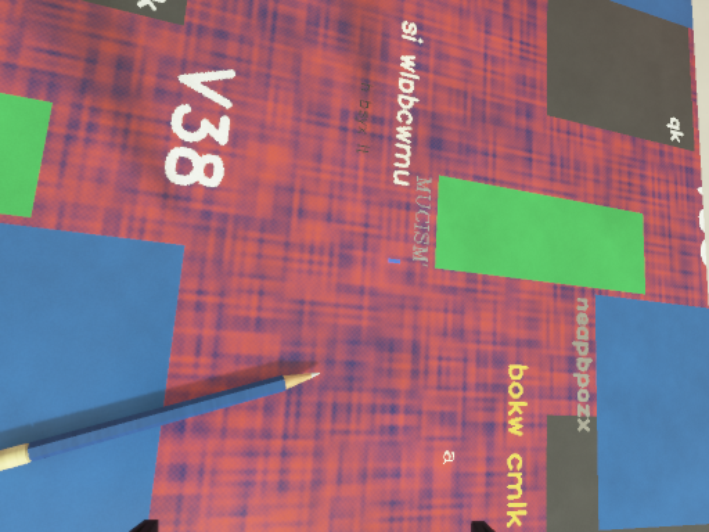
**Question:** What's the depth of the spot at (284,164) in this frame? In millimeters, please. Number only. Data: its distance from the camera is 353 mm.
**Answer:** 353

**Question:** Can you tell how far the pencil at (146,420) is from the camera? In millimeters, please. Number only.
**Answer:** 292

